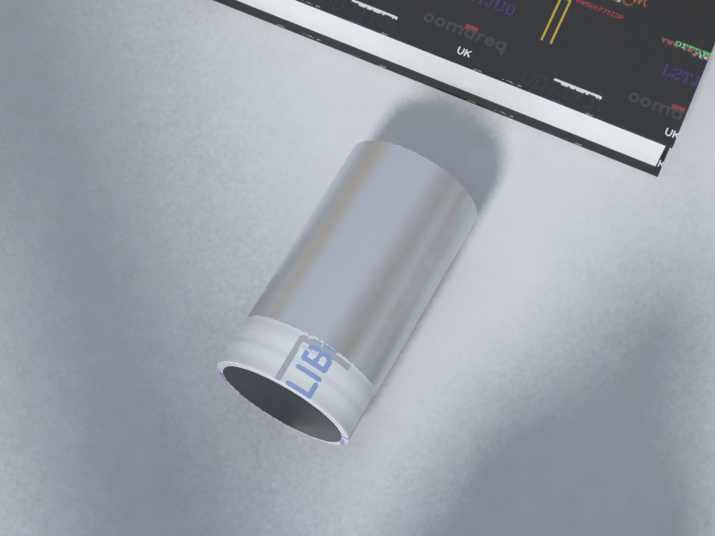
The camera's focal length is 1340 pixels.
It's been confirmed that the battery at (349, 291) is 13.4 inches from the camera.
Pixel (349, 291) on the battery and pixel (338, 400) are 1.1 inches apart.
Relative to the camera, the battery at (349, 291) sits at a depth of 13.4 inches.
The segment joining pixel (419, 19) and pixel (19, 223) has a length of 5.2 inches.
